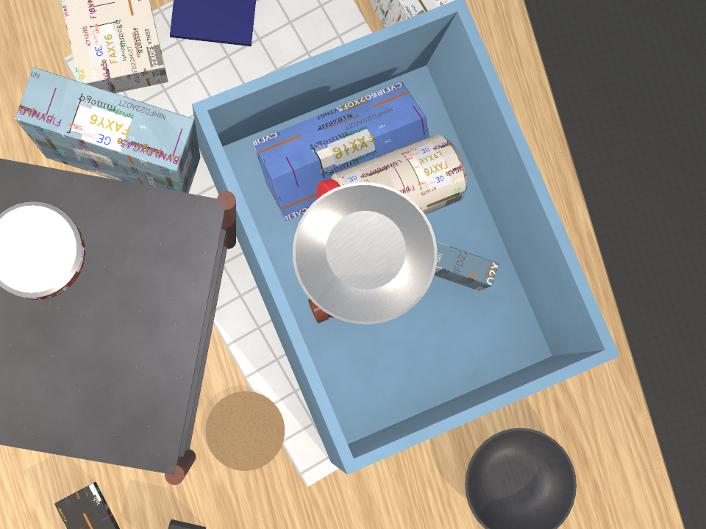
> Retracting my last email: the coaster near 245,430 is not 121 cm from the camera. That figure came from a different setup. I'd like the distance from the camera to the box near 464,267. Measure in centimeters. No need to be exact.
The box near 464,267 sits about 143 cm away.
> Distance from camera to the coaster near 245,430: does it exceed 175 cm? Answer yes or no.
No
